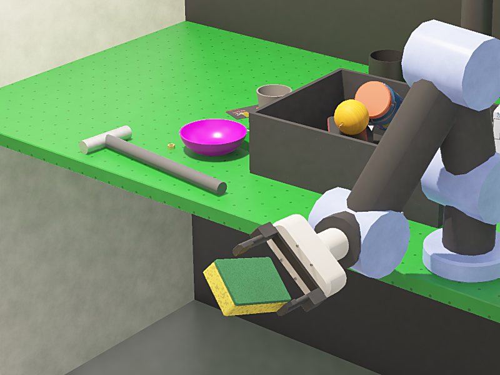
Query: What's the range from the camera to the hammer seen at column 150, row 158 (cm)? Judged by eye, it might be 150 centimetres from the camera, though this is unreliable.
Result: 256 centimetres from the camera.
